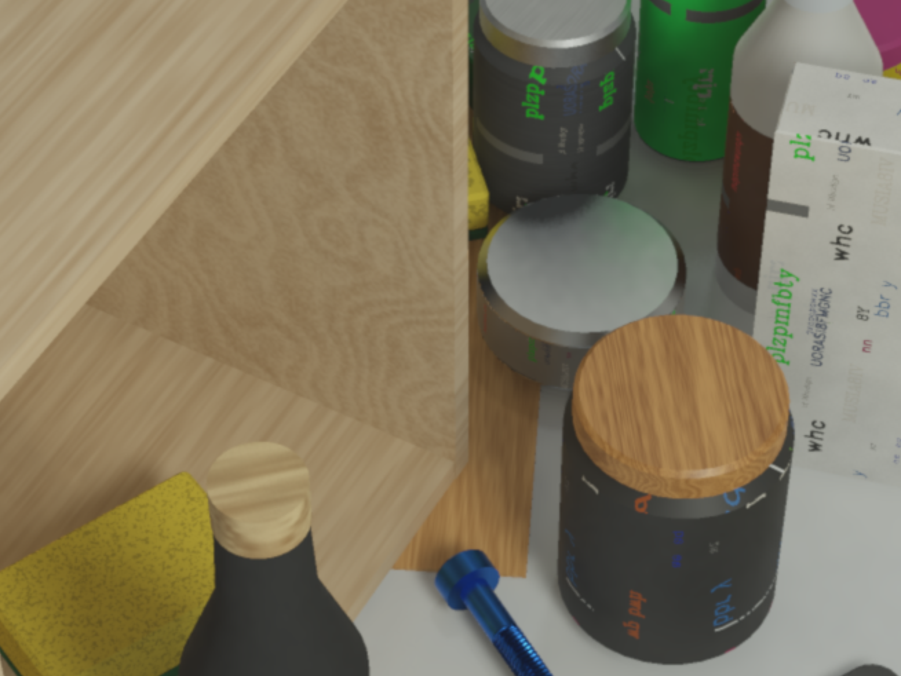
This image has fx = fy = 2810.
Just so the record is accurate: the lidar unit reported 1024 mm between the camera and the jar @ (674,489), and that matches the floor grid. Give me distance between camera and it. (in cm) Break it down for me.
Distance from the camera ≈ 102.4 cm (from the question)
Answer: 102.4 cm
